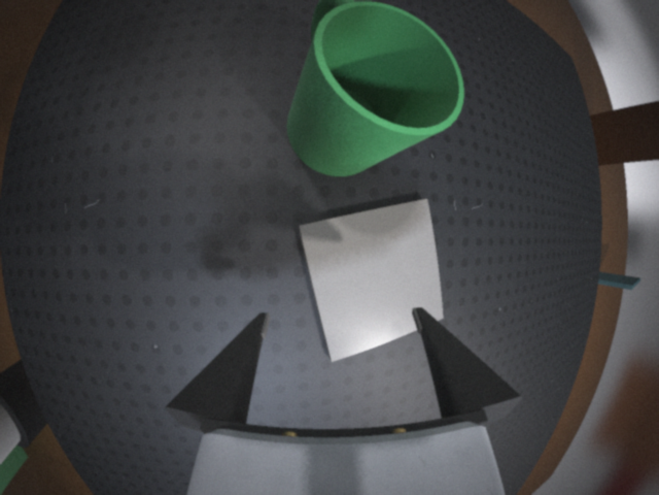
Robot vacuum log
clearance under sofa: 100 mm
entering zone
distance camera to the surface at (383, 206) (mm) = 189
